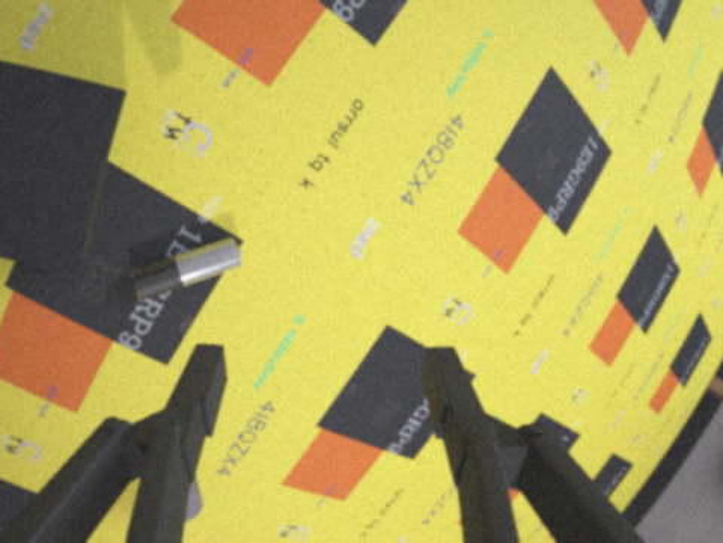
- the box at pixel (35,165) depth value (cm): 15.1
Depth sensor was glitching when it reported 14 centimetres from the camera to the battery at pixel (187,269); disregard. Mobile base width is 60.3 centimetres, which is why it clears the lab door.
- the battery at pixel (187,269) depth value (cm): 21
